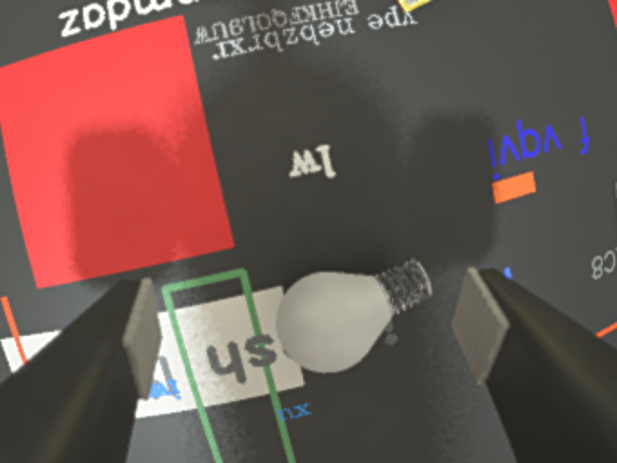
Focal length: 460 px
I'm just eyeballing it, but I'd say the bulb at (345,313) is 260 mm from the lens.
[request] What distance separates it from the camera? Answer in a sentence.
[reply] Seen from the camera, the bulb at (345,313) lies at a depth of 121 mm.
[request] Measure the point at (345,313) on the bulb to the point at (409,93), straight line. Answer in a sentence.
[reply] In the real scene, the point at (345,313) on the bulb and the point at (409,93) are separated by 75 mm, point to point.
